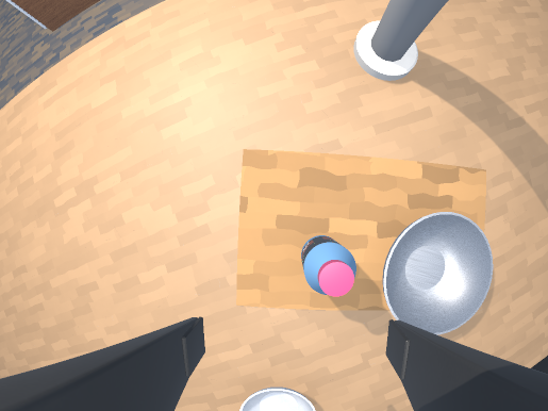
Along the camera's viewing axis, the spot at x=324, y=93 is 39cm out.
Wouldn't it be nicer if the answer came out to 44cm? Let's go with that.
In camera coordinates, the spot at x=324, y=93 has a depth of 39cm.
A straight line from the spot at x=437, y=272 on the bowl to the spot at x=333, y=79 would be 30cm long.
